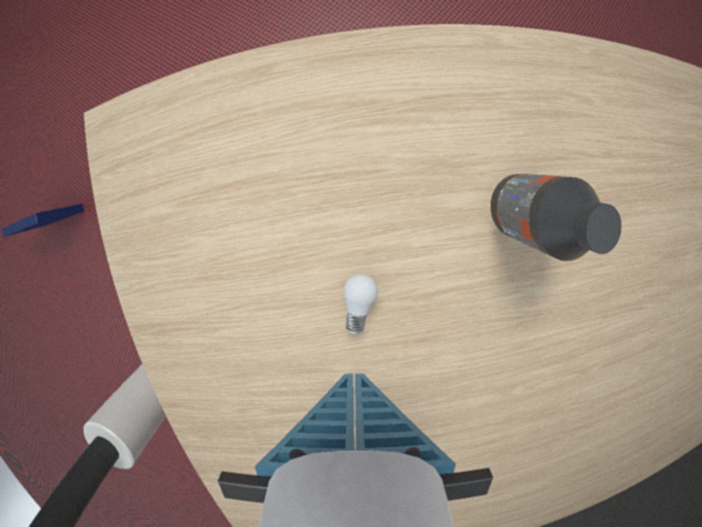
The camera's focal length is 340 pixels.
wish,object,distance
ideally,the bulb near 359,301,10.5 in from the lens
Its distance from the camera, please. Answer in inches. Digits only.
10.4
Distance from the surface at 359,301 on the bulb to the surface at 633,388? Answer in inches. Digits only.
16.3
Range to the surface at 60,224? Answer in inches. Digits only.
47.1
